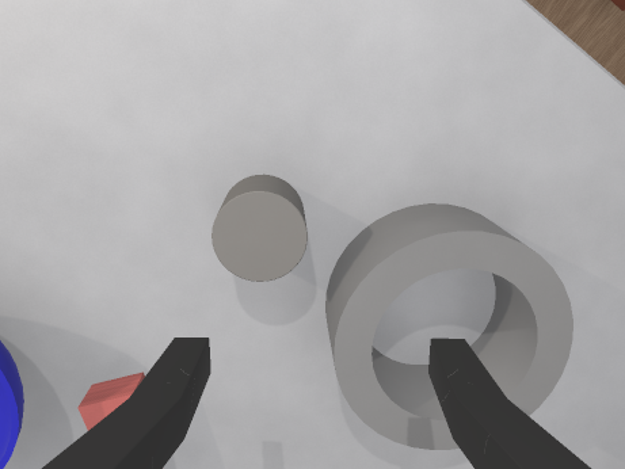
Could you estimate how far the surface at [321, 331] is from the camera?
27.3 centimeters
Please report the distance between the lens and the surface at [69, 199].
24.5 centimeters
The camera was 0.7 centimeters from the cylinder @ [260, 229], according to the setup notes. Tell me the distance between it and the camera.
I think there's been a mix-up: it looks like 21.5 centimeters, not 0.7 centimeters.
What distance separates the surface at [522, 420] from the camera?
10.7 centimeters
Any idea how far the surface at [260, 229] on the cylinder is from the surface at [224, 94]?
6.8 centimeters
